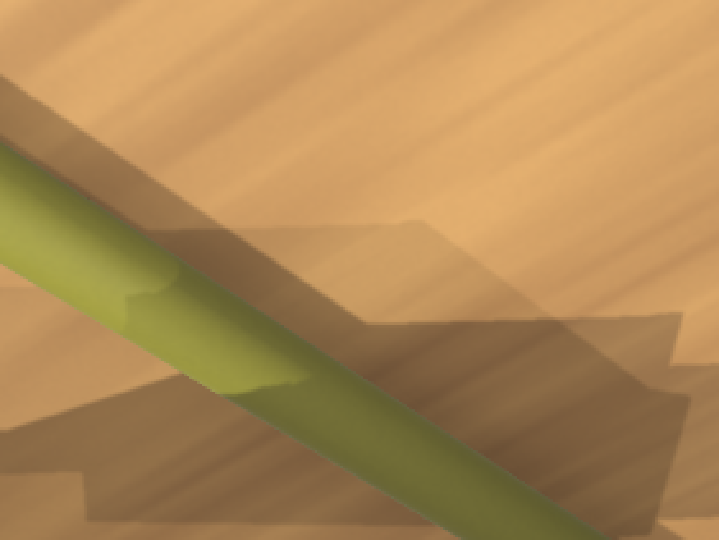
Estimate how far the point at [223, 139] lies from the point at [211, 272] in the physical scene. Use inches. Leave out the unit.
0.5
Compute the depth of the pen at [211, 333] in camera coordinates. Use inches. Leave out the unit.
3.3
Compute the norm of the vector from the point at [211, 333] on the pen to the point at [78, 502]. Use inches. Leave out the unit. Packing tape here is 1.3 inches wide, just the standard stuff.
1.2
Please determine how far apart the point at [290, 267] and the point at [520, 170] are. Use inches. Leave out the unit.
0.8
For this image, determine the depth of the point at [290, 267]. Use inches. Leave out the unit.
3.6
